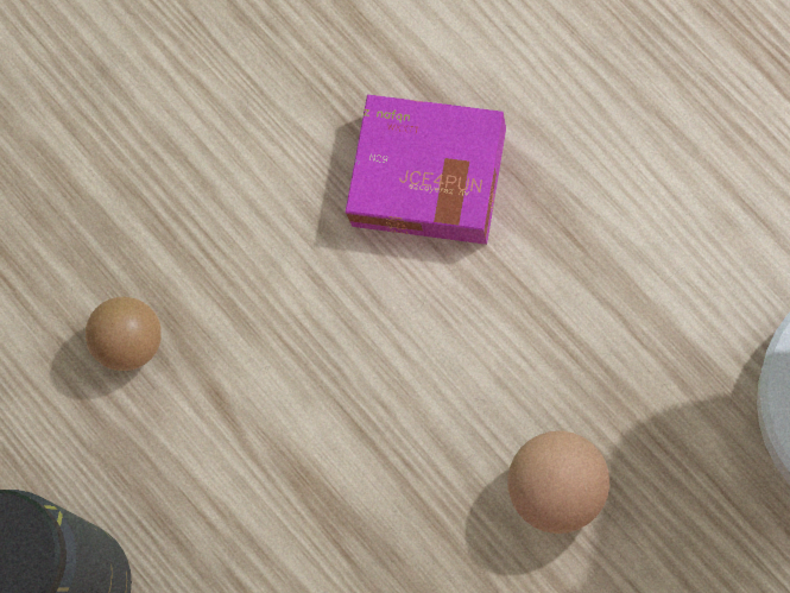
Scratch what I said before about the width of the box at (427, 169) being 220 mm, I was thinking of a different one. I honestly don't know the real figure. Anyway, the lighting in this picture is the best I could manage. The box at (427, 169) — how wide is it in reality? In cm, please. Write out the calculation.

Depth ≈ 109.4 cm
Edge pixels: (355, 159), (496, 178)
Apparent size = √((496 − 355)² + (178 − 159)²) = 142 px
Focal length ≈ 1880 px
Actual size = depth × apparent size ÷ focal length = 109.4 × 142 ÷ 1880 = 8.3 cm
